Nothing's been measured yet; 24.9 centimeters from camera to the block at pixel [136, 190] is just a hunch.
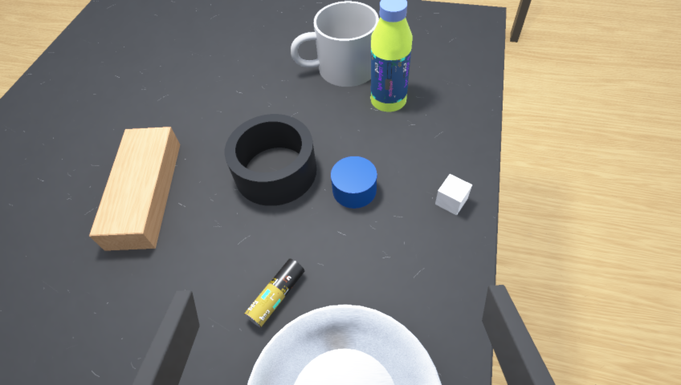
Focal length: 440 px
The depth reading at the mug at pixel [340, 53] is 57.7 centimeters.
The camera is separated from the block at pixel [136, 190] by 49.4 centimeters.
